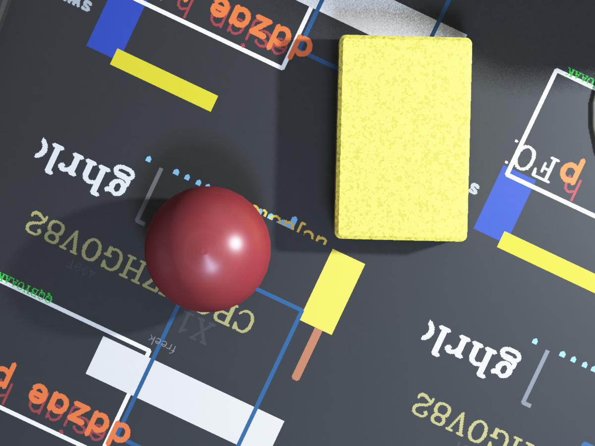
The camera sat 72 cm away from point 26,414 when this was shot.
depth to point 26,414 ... 72 cm
